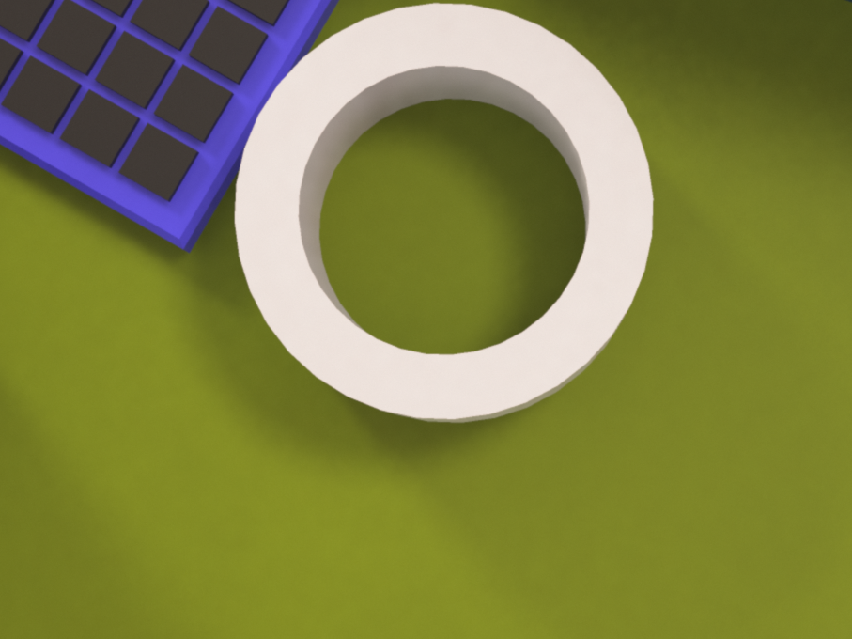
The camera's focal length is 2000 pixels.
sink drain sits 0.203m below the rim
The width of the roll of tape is 0.109m.
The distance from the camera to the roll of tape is 0.532m.
